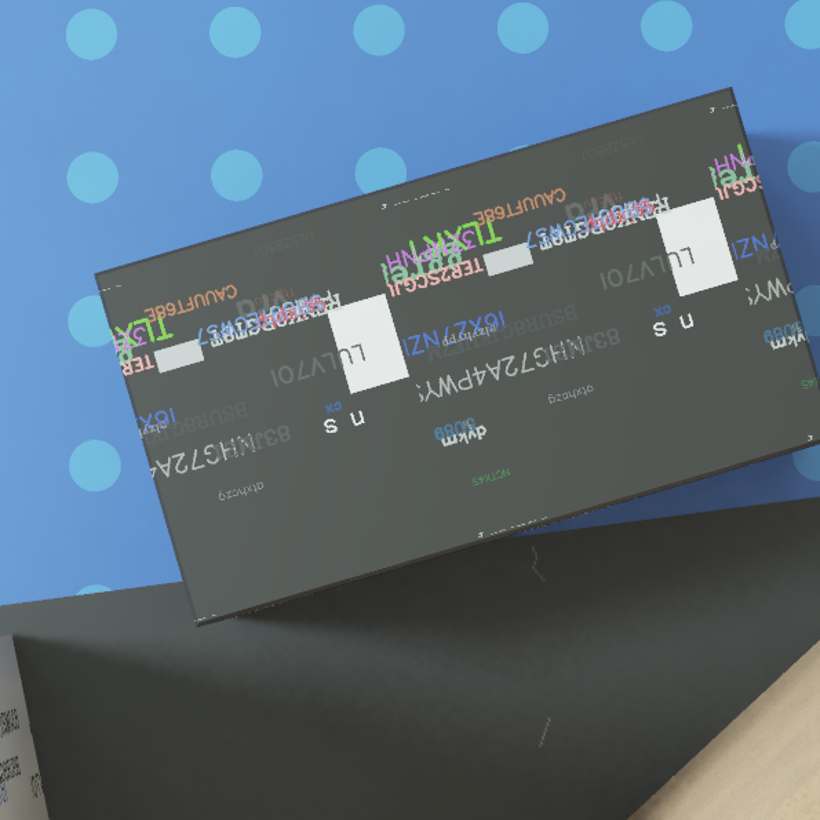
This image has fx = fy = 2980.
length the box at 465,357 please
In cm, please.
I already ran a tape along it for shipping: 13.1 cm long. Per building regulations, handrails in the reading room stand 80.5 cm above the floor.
It's 13.1 cm long.
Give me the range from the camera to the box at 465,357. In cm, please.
Depth: 58.8 cm.
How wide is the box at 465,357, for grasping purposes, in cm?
7.2 cm wide.
